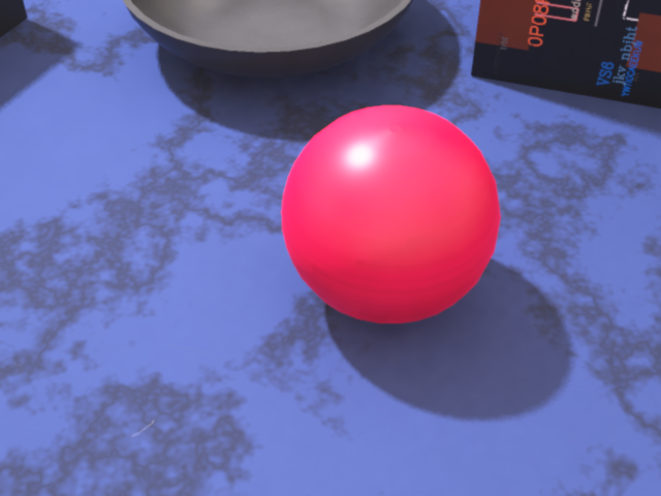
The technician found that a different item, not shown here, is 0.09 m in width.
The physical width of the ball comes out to 0.064 m.
